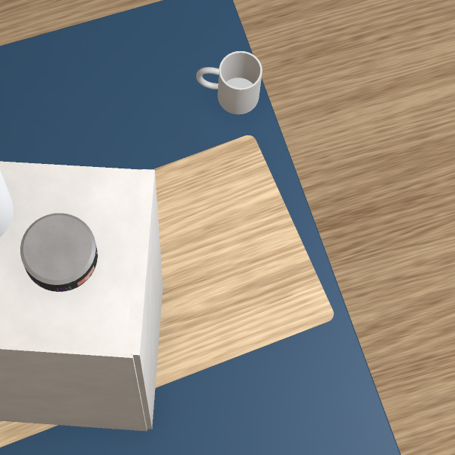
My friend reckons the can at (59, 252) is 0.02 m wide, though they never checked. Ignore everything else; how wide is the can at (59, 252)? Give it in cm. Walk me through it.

Distance from the camera ≈ 127.3 cm
Opposite edges: (22, 261), (95, 243)
Size in pixels = √((95 - 22)² + (261 - 243)²) = 75 px
Focal length ≈ 1140 px
Actual size = distance from the camera · size in pixels / focal length = 127.3 · 75 / 1140 = 8.4 cm
